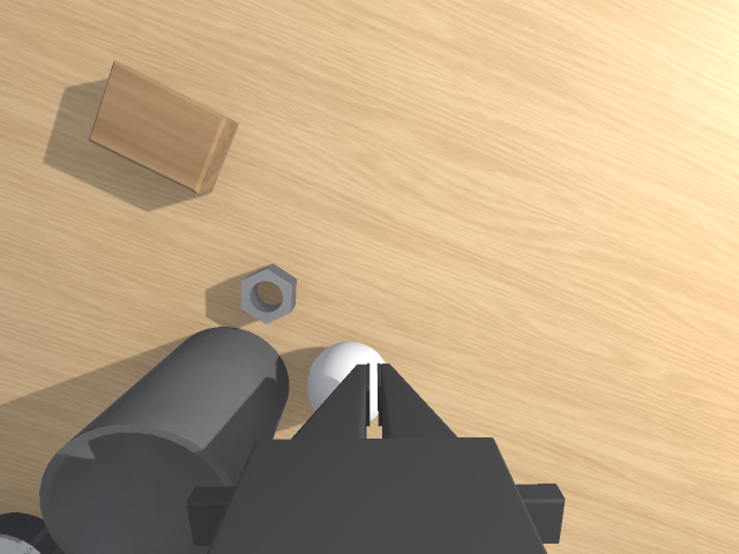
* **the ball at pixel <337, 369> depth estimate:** 183 mm
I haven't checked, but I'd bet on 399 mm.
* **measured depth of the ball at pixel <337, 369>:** 183 mm
